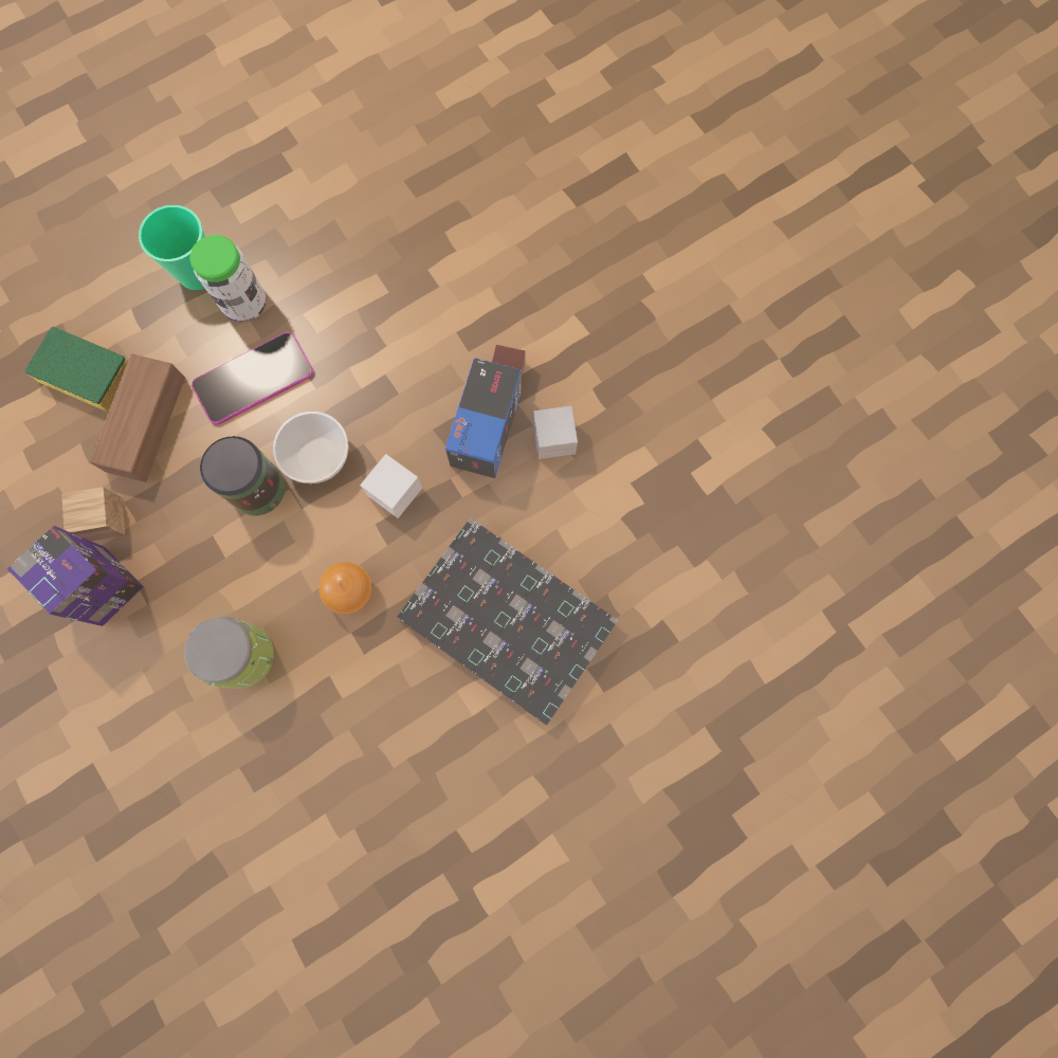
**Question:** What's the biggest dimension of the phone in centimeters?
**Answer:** About 15 cm.

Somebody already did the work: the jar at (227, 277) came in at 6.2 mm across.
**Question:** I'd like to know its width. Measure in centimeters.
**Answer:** It looks closer to 6.2 cm, so I'd double-check that 6.2 mm.

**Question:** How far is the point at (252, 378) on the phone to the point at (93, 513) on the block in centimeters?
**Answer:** About 26.5 cm.

